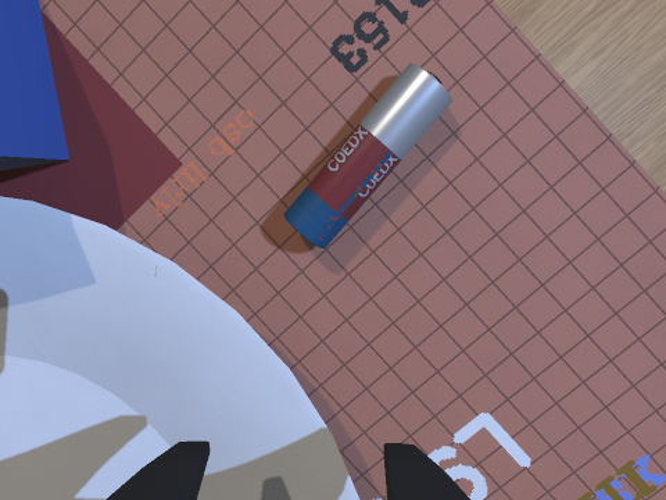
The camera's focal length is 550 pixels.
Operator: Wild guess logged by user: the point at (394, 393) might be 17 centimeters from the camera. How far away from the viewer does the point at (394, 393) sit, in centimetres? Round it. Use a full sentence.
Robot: The camera depth at the point at (394, 393) is 16 centimeters.
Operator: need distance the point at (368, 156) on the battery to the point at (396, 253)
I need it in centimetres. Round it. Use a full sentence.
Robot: A string stretched from the point at (368, 156) on the battery to the point at (396, 253) would measure 3 centimeters.
